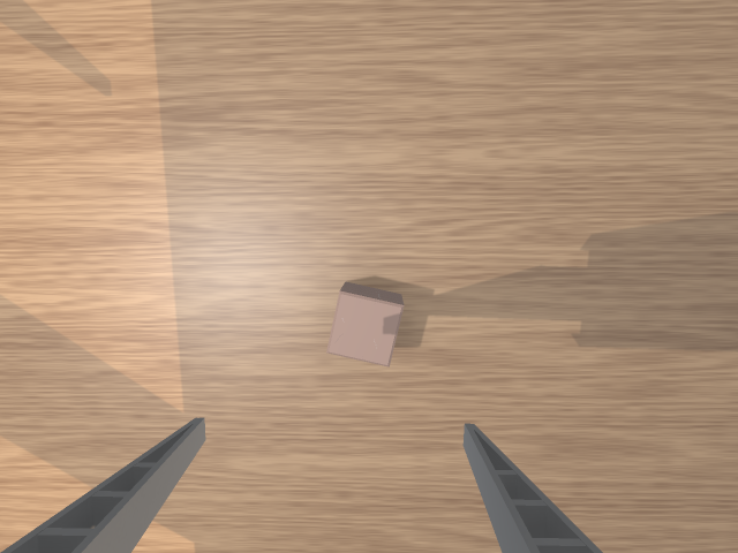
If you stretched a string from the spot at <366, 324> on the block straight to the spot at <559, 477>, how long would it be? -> Around 18.4 cm.
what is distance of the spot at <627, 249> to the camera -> Around 25.7 cm.
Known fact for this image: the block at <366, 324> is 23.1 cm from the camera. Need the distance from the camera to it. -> 23.1 cm.
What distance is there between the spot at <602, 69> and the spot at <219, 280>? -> Around 27.7 cm.
